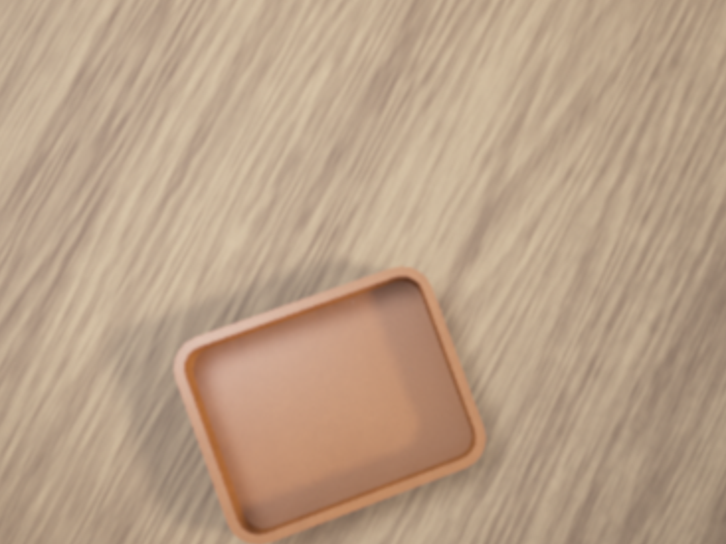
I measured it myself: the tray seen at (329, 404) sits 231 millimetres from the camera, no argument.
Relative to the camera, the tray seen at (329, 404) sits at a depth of 231 millimetres.
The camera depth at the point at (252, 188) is 245 millimetres.
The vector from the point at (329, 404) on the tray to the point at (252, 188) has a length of 73 millimetres.
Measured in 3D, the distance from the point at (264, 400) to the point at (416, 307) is 56 millimetres.
